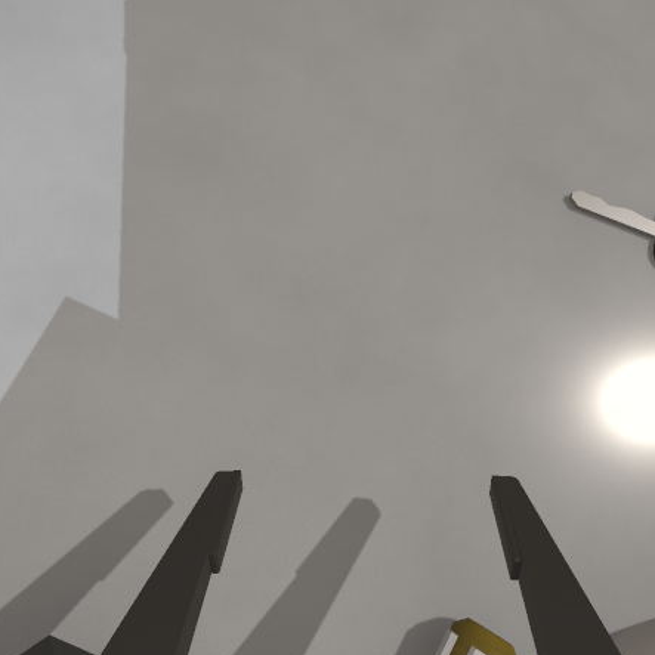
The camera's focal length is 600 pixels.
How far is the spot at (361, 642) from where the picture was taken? 16.5 centimetres
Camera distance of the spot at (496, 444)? 18.1 centimetres
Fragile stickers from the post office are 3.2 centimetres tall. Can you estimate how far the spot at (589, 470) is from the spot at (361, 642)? 8.4 centimetres
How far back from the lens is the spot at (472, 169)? 20.3 centimetres
